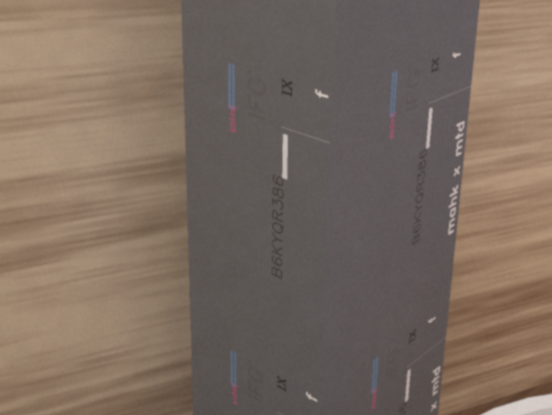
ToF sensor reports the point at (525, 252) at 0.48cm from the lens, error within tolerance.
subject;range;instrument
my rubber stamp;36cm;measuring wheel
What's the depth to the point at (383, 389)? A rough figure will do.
Looks like 19cm.

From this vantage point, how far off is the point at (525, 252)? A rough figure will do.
It looks closer to 27cm, so I'd double-check that 0.48cm.

